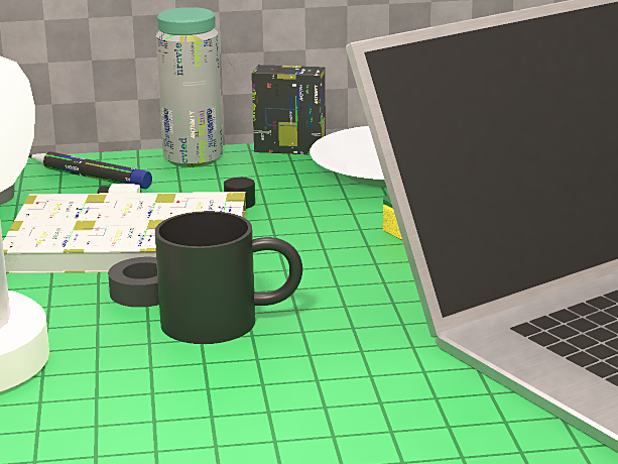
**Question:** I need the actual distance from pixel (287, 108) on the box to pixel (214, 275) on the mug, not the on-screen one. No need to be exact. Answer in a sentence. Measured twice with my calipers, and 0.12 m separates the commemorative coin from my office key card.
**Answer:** That's roughly 0.42 m.

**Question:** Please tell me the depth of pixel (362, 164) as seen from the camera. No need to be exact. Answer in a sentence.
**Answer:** I'd estimate 1.35 m.

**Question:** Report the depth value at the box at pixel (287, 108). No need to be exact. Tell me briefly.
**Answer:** Estimated at 1.38 m.

